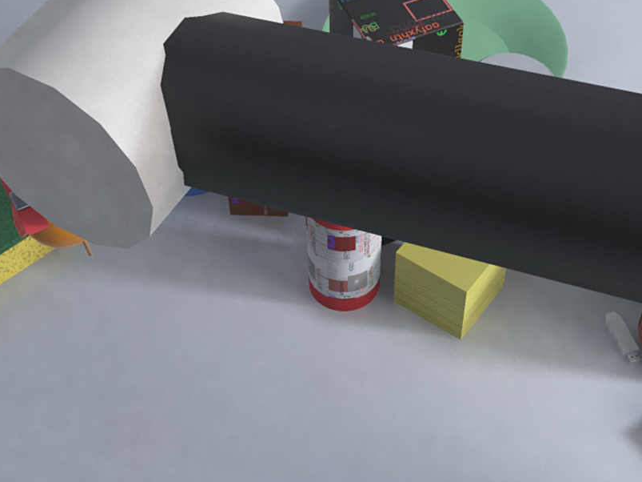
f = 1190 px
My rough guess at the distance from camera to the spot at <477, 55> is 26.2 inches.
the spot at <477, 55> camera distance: 40.8 inches
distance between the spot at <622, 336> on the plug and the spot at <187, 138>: 18 inches
